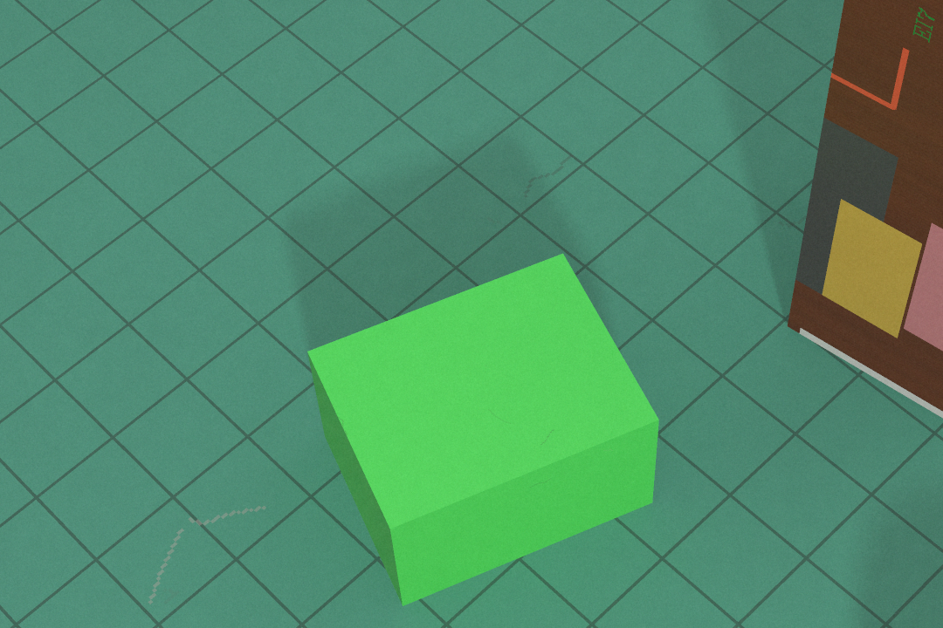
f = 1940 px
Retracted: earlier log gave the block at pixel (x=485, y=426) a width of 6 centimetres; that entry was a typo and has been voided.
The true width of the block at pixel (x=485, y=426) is 5 centimetres.
